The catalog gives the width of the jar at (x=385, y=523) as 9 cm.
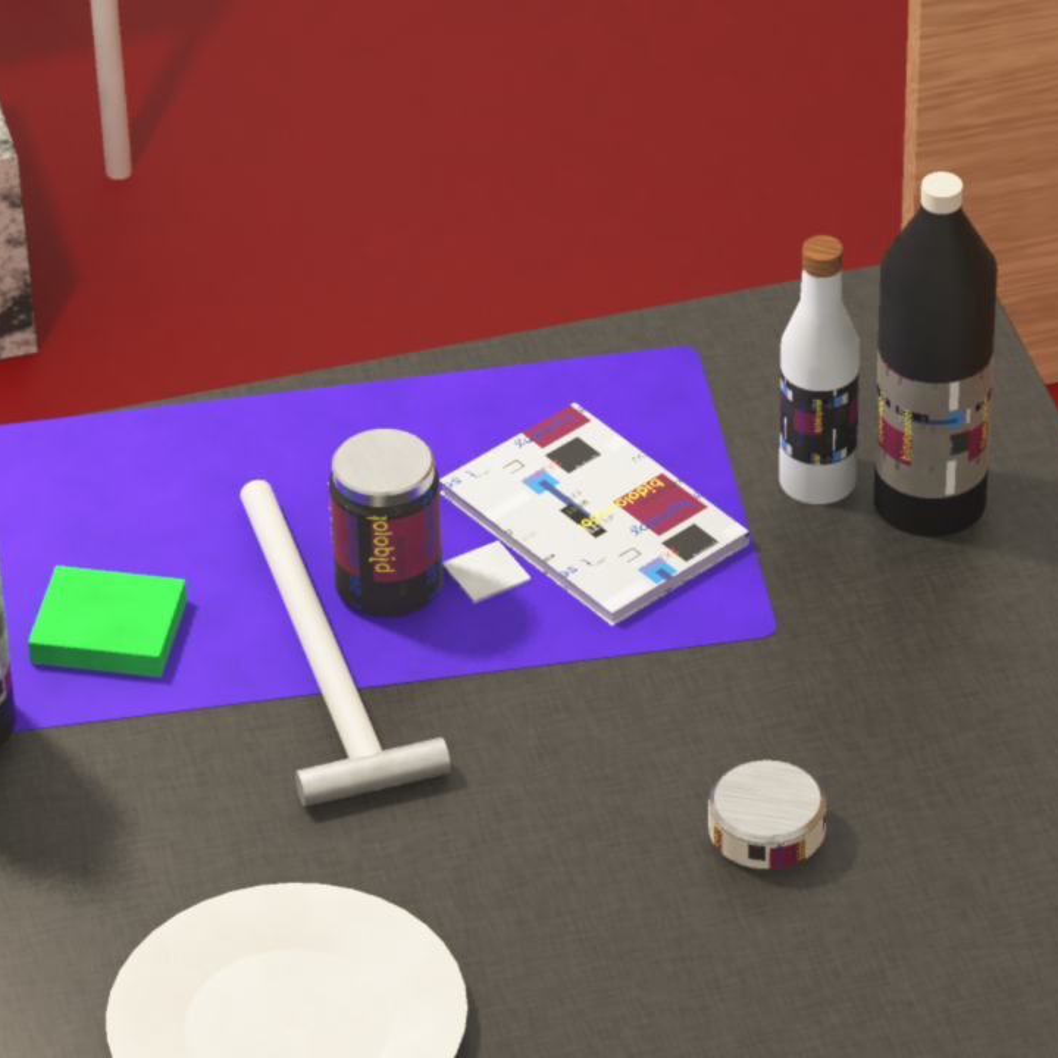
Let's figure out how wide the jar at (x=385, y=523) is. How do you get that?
Actual size = 9.0 cm (from the question)
Answer: 9.0 cm
